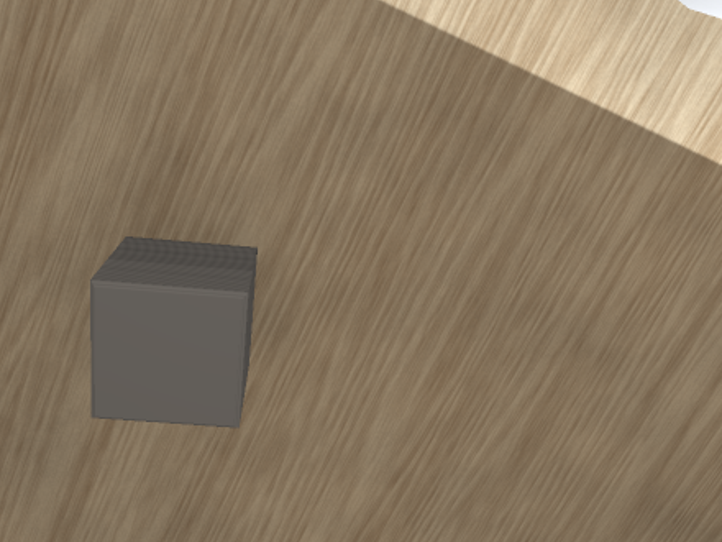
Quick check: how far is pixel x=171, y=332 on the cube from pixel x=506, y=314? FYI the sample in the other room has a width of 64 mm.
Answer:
Around 98 mm.
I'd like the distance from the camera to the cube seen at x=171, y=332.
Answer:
Around 161 mm.
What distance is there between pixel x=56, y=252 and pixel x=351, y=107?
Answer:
Around 91 mm.
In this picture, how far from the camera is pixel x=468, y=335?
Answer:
Around 207 mm.
